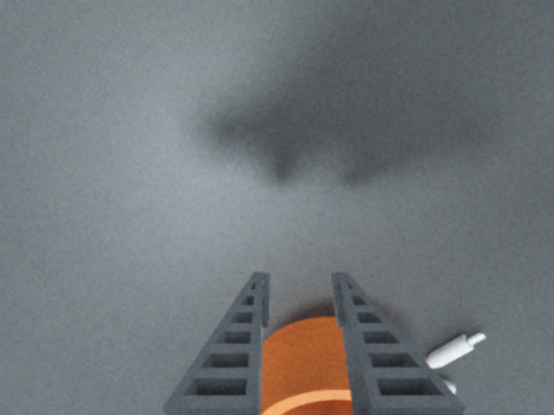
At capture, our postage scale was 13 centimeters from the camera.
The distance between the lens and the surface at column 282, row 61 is 15 centimeters.
